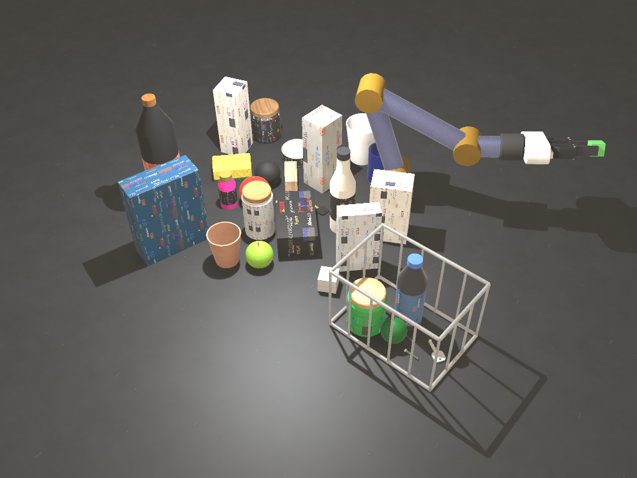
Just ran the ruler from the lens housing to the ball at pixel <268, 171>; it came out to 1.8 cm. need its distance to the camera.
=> Roughly 1.77 metres. The 1.8 cm figure must have the wrong number or unit.
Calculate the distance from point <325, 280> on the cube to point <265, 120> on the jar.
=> 0.56 metres
